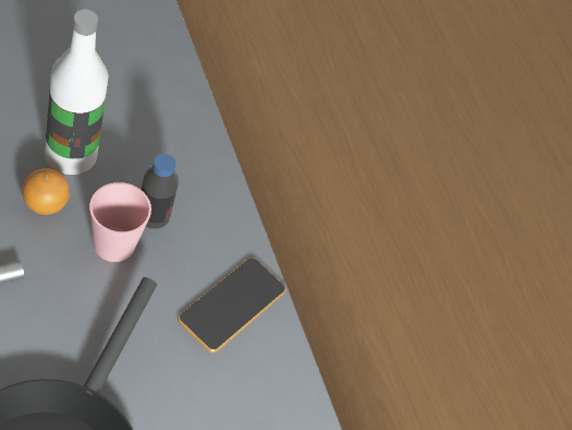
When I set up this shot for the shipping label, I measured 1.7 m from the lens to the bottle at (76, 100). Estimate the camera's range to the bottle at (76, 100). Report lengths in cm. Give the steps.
Distance = 170.0 cm (as stated)
Answer: 170.0 cm
